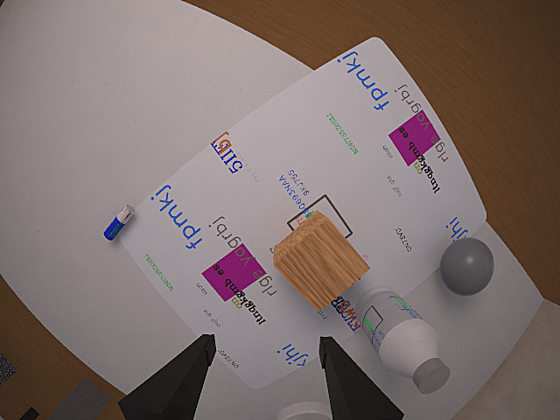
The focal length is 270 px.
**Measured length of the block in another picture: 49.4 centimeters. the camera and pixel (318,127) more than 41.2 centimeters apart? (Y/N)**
N

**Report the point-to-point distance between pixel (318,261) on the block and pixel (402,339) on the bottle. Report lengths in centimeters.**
About 10.3 centimeters

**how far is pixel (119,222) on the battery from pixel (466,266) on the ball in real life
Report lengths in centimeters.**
About 39.4 centimeters

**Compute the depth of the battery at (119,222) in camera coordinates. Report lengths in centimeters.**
About 27.1 centimeters

